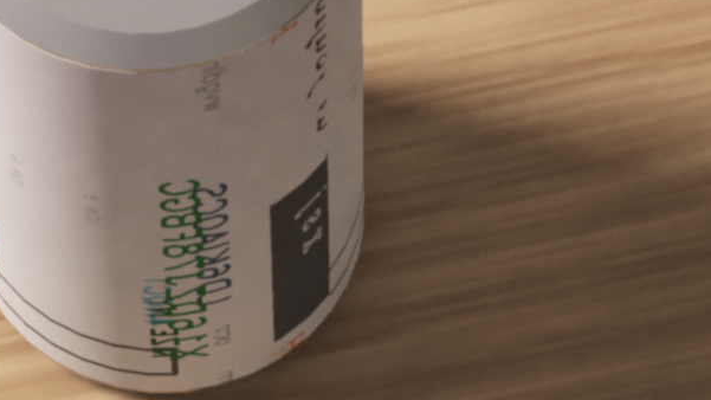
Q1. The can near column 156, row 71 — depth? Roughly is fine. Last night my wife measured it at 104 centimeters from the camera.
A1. 104 centimeters.

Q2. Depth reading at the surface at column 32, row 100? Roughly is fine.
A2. 106 centimeters.

